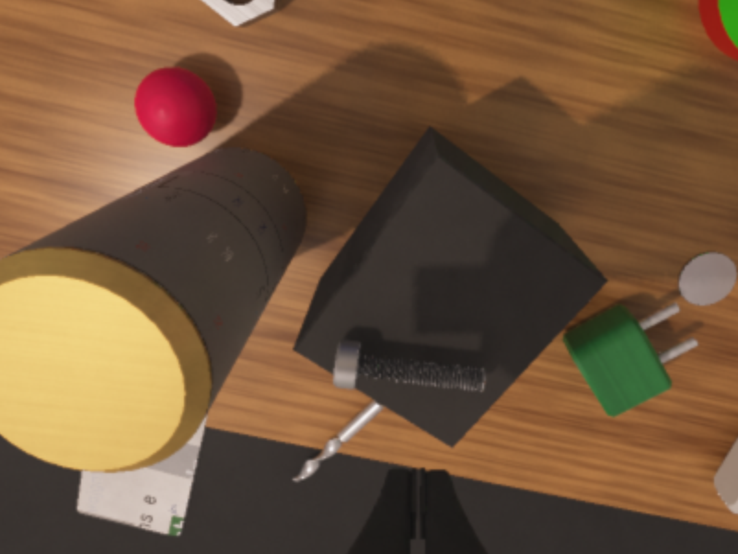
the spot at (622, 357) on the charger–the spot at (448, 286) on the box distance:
9.8 cm
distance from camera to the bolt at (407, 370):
18.1 cm
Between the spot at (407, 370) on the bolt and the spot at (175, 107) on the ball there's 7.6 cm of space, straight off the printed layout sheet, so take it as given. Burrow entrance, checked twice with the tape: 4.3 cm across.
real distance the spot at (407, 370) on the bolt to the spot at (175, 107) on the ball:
7.6 cm
